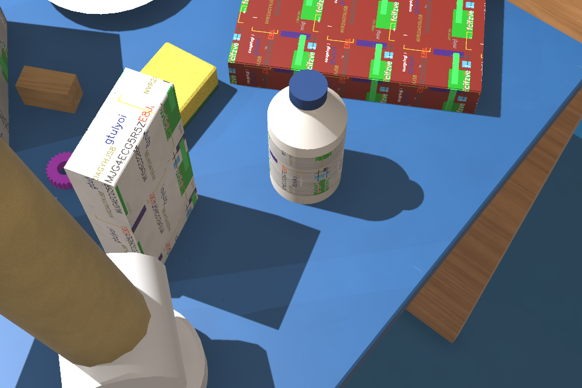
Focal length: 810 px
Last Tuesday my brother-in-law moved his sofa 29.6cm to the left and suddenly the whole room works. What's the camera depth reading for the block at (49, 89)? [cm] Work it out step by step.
Actual size ≈ 3.7 cm
Edge pixels: (45, 108), (52, 70)
Apparent size = √((52 − 45)² + (108 − 70)²) = 39 px
Distance from the camera = focal length × actual size ÷ apparent size = 810 × 3.7 ÷ 39 = 76.8 cm
